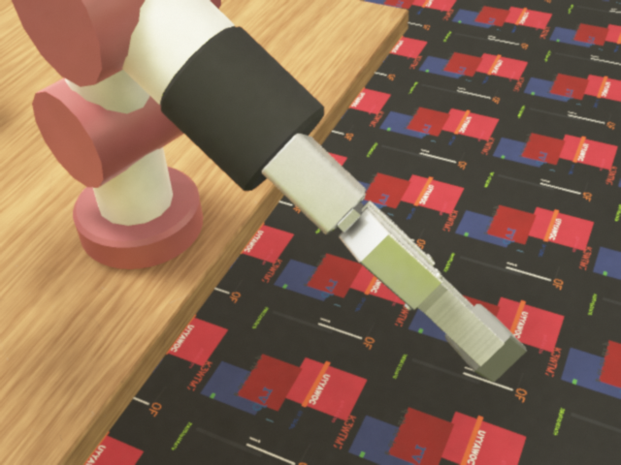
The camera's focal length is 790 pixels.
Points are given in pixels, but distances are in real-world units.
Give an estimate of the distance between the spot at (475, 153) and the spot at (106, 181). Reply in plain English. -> That's roughly 151 cm.
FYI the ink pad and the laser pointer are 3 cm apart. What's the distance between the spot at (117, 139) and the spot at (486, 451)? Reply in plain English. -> Around 103 cm, point to point.
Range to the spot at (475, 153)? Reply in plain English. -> The camera is 203 cm from the spot at (475, 153).
